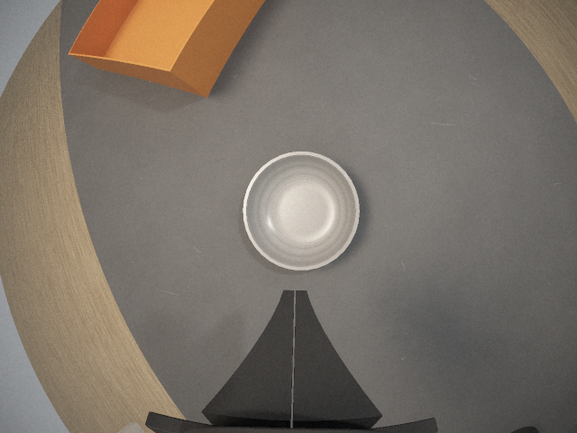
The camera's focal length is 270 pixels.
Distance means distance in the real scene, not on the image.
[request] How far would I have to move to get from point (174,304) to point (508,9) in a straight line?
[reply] Just about 2.062 m.
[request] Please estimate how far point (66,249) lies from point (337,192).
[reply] Looks like 2.399 m.
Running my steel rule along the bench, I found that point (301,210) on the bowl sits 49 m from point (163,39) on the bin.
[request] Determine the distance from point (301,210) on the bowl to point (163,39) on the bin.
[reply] 49 m can't be right. It looks like about 0.318 m.
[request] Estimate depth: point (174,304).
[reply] 0.297 m from the camera.
